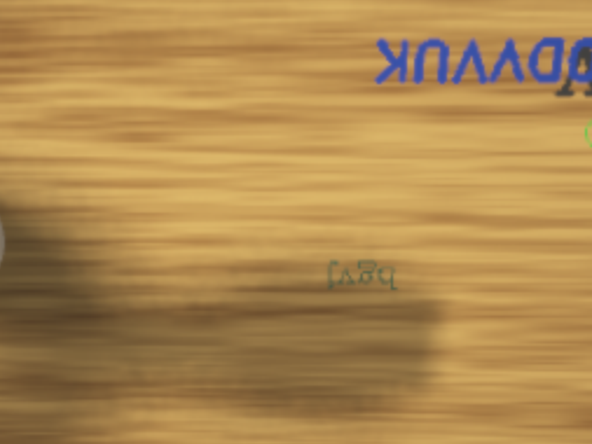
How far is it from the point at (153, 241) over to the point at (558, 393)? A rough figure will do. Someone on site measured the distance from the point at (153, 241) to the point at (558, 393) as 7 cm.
7 cm
